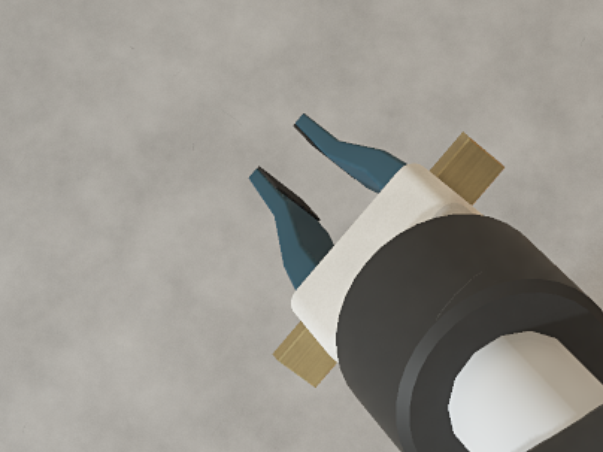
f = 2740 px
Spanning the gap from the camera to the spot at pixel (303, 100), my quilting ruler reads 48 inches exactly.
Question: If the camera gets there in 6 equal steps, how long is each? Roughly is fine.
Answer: 8 inches

